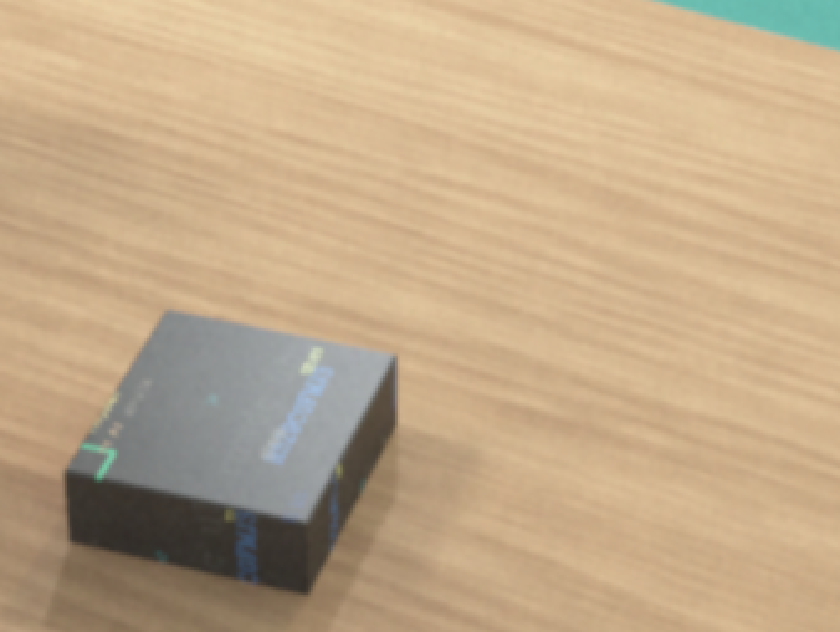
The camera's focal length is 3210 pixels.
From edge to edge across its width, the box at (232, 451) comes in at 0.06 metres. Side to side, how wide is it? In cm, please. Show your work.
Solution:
True size = 6.0 cm (from the question)
So the width is 6.0 cm.
